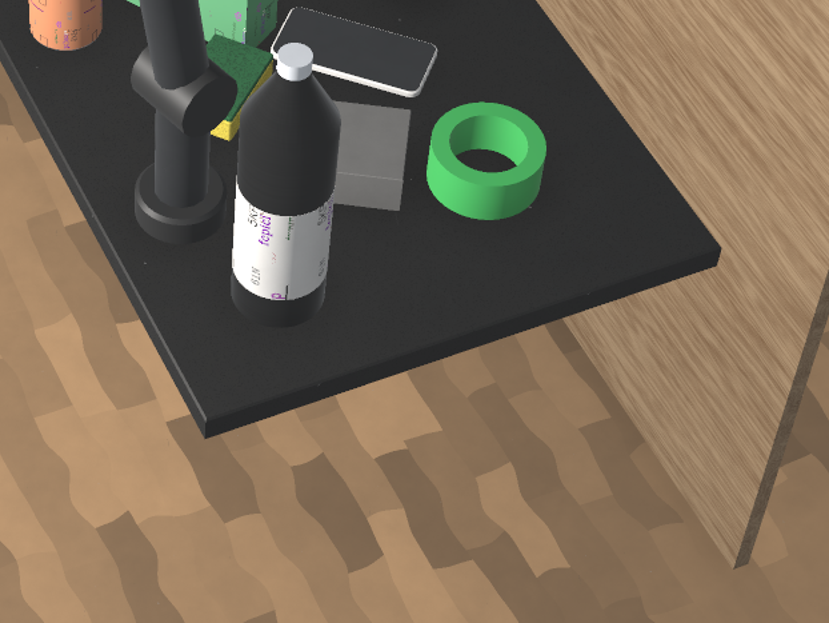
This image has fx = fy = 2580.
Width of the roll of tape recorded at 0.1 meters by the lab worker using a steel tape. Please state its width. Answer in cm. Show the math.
Real size ≈ 10.0 cm (from the question)
Answer: 10.0 cm
